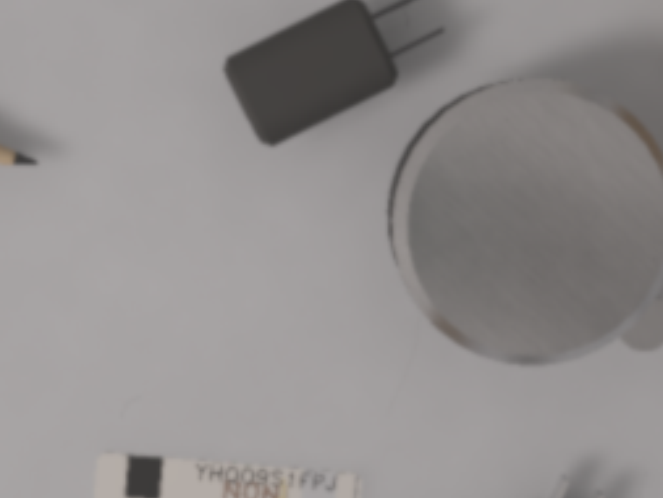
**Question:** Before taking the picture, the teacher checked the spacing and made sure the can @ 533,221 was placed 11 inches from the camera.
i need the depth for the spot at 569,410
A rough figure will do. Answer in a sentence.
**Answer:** Measured from the camera, the spot at 569,410 is 13 inches away.

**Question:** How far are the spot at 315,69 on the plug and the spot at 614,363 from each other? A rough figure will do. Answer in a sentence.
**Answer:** The Euclidean distance from the spot at 315,69 on the plug to the spot at 614,363 measures 5 inches.

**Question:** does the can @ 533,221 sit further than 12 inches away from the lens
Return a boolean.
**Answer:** False

